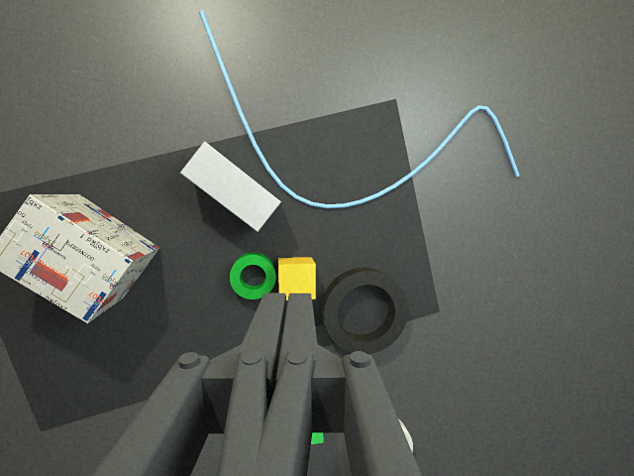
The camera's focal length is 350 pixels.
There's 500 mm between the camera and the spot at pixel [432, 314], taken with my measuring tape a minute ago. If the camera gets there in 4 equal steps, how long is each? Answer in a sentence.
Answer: That comes to 125 mm.
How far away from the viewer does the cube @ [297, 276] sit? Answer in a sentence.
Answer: It's 422 mm away.
